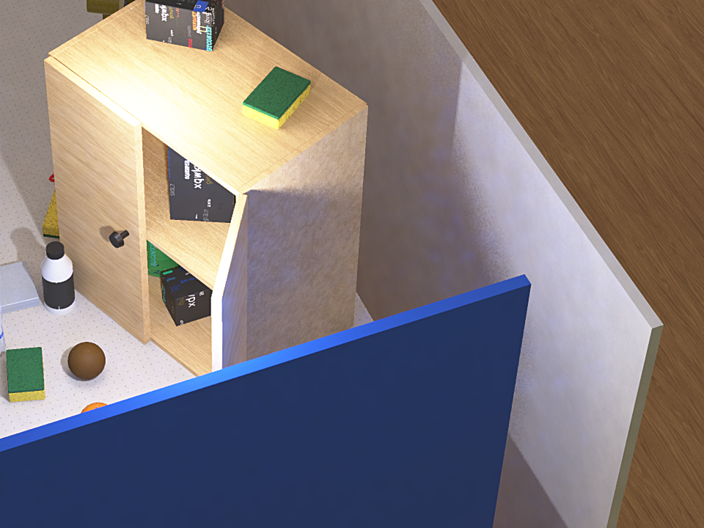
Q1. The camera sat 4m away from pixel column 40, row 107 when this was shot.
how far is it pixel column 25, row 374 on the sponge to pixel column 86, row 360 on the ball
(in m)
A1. 0.11

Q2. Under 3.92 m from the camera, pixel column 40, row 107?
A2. No.

